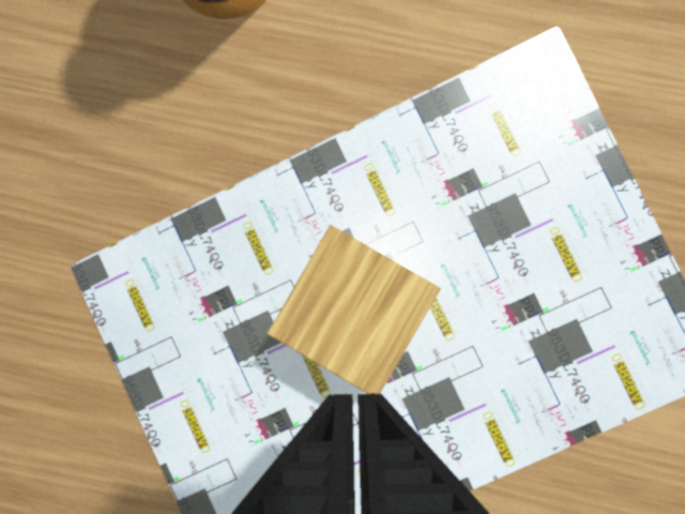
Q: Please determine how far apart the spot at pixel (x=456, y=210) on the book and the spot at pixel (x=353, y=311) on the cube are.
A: 6.4 cm
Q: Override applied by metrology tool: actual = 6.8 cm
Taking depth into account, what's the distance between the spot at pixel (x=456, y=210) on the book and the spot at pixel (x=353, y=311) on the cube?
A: 6.8 cm
